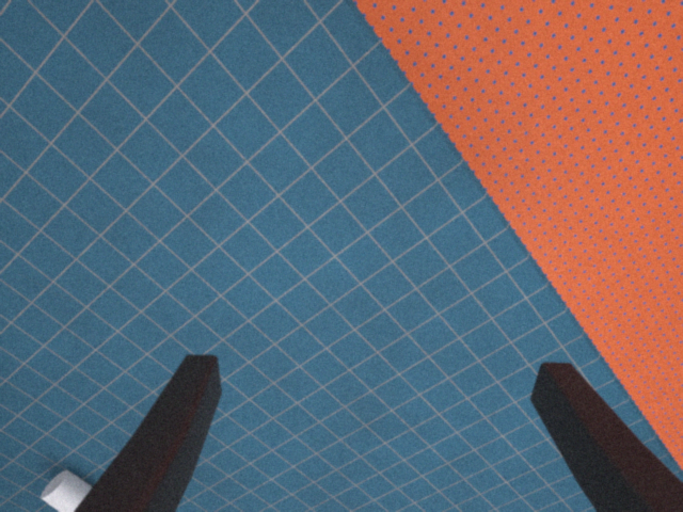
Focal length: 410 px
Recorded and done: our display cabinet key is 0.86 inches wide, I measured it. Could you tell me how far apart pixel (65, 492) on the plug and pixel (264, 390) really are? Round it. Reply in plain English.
Straight-line distance, pixel (65, 492) on the plug to pixel (264, 390): 5 inches.
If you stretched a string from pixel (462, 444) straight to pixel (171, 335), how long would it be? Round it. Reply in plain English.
Pixel (462, 444) and pixel (171, 335) are 6 inches apart.
